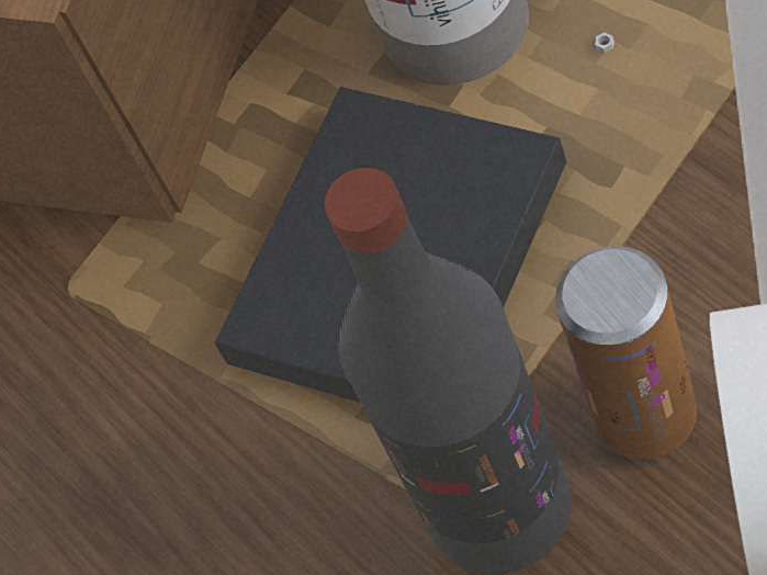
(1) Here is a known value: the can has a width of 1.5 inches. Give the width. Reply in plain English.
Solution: The true width of the can is 1.5 inches.
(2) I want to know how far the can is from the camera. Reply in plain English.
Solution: The scene depth at the can is 31 inches.
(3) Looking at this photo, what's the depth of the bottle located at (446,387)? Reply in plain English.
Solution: Relative to the camera, the bottle located at (446,387) sits at a depth of 28.7 inches.
